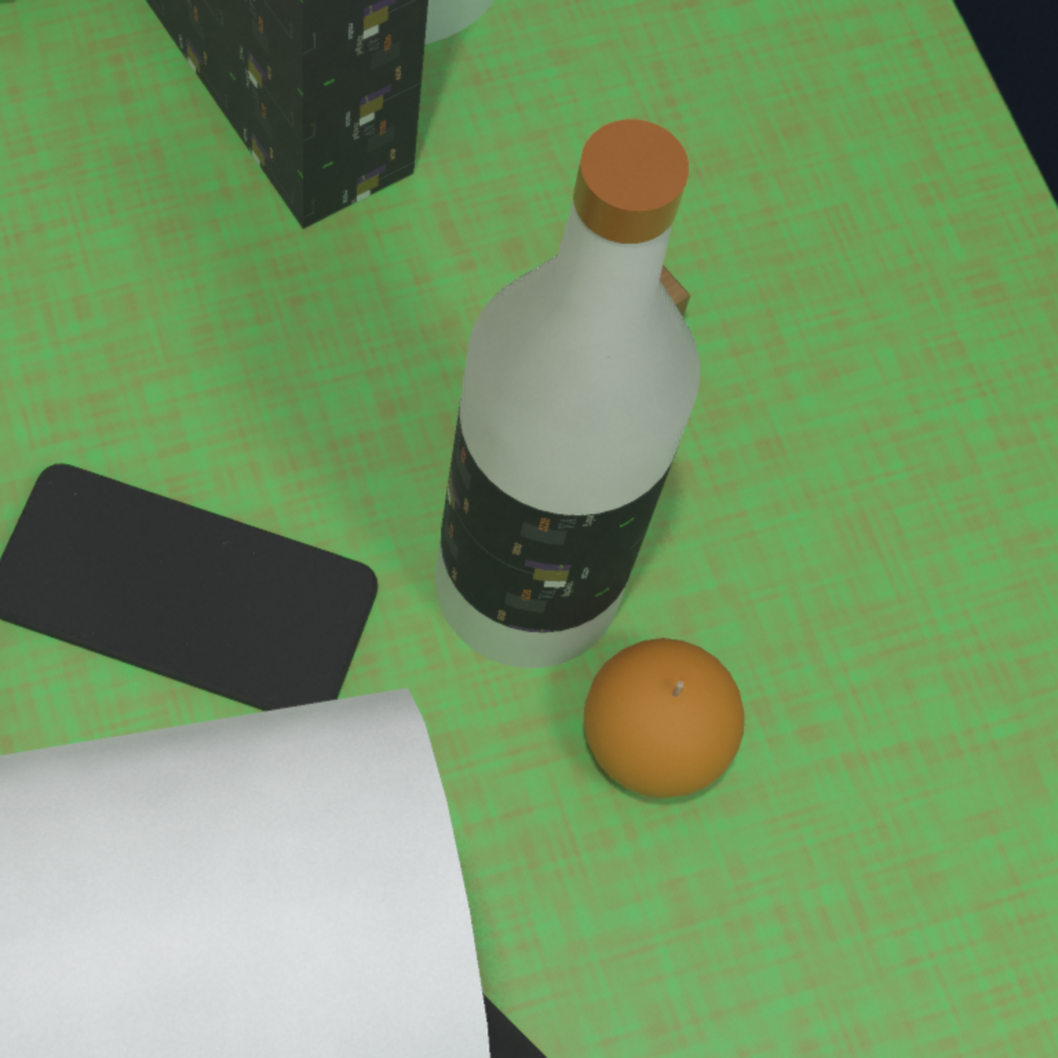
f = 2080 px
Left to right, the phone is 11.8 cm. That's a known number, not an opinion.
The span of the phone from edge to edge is 11.8 cm.
